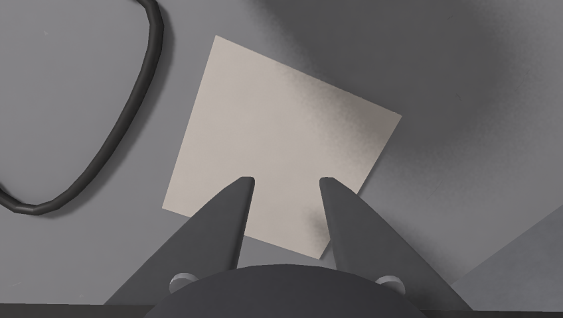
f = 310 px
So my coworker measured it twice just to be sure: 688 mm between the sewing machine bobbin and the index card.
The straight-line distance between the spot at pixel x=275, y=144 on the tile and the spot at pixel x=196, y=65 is 57 mm.
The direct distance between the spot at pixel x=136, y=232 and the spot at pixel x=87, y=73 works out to 97 mm.
